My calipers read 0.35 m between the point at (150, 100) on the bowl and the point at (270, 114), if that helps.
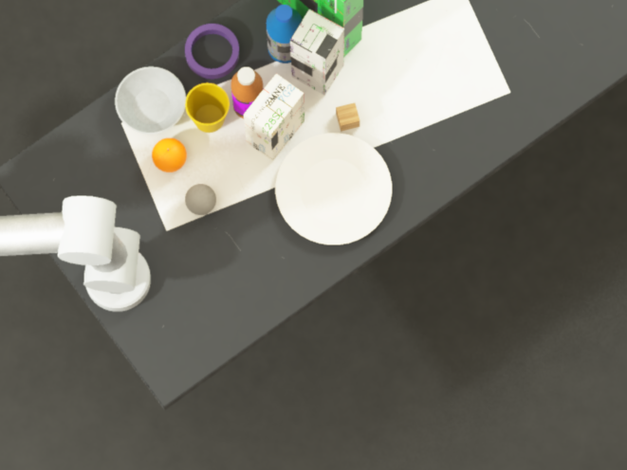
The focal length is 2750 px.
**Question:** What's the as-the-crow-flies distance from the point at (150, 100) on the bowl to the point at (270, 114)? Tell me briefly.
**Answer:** 0.35 m

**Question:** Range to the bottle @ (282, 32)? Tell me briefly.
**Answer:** Depth: 5.92 m.

